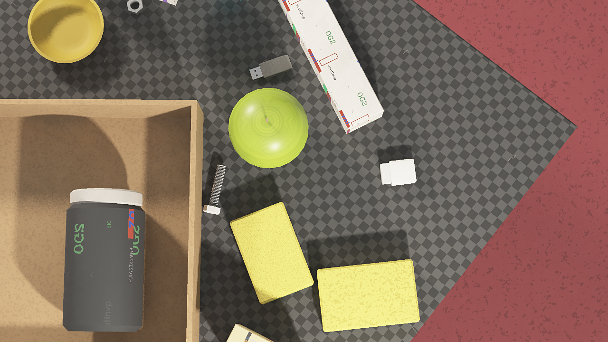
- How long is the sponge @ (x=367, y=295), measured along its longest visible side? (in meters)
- 0.1 meters.
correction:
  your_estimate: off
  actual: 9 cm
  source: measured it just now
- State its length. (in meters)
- 0.09 meters.
